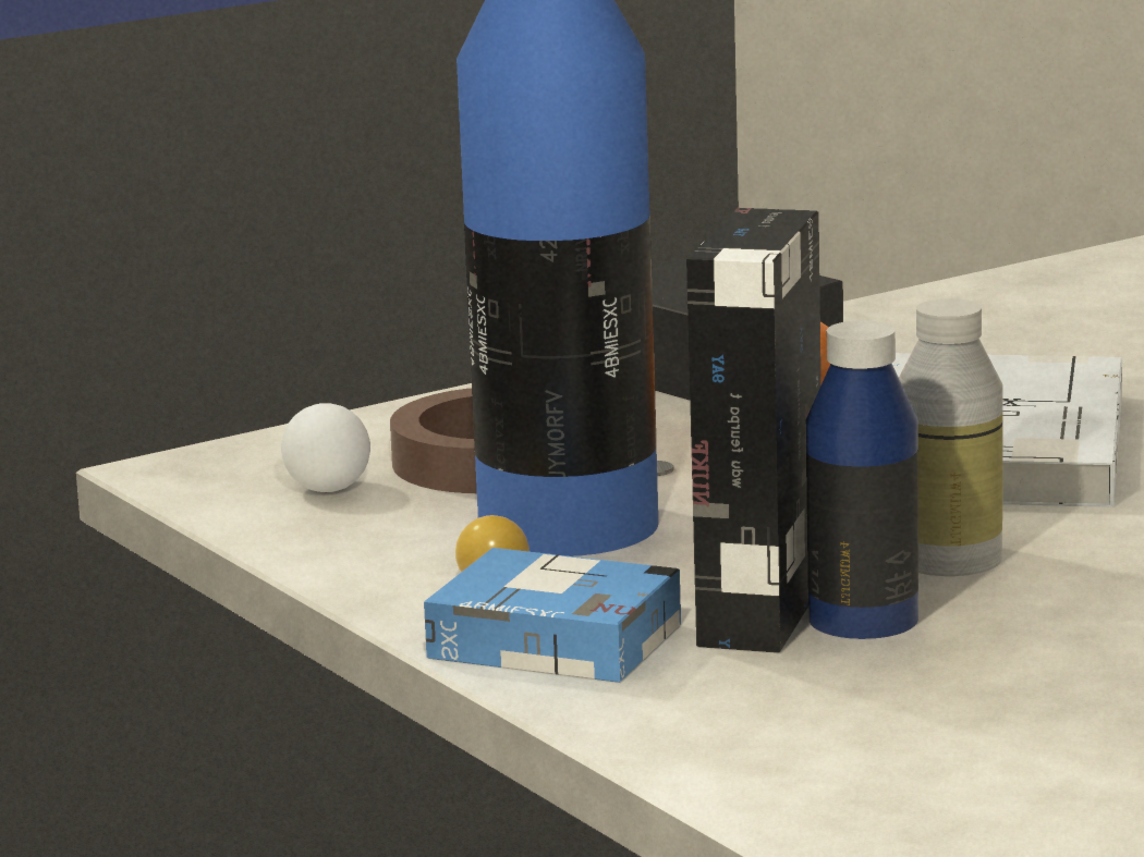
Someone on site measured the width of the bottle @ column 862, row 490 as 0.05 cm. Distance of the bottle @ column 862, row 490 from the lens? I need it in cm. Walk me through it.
0.05 cm can't be right, so I'll go by the picture.
Real size: about 4.9 cm
Opposite edges: (806, 479), (917, 479)
Size in the image = 917 - 806 = 111 px
Focal length: about 3330 px
Depth = focal length * real size / size in the image = 3330 * 4.9 / 111 = 147.0 cm
